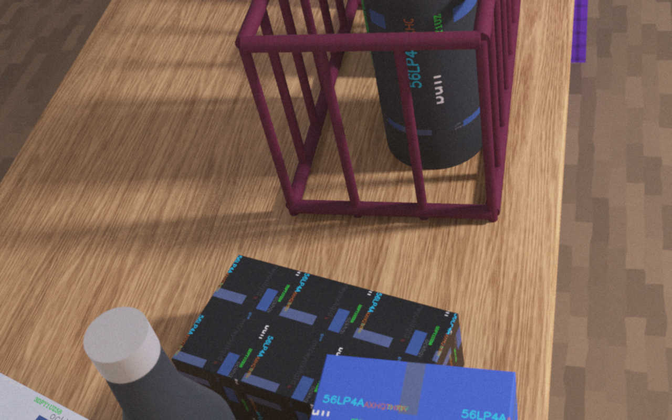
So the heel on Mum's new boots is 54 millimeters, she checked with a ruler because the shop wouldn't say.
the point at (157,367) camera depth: 412 millimeters
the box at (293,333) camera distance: 595 millimeters
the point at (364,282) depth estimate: 692 millimeters
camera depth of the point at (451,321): 580 millimeters
